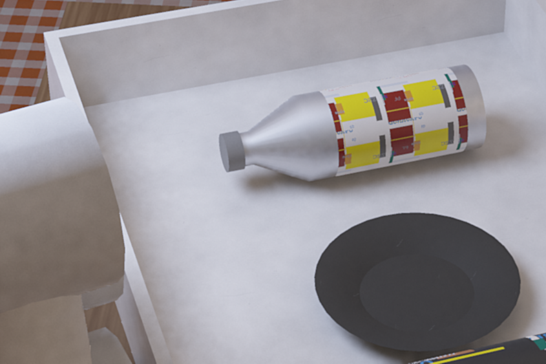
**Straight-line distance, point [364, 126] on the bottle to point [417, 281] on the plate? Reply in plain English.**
As the crow flies, point [364, 126] on the bottle to point [417, 281] on the plate is 0.13 meters.

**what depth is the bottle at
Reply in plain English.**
In camera coordinates, the bottle has a depth of 1.49 meters.

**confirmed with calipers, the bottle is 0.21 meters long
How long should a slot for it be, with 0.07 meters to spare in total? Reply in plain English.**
Going by the figure you gave, it's 0.28 meters.

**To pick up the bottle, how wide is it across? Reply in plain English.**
Edge to edge, the bottle spans 0.07 meters.

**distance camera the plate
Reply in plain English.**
Along the camera's viewing axis, the plate is 1.45 meters out.

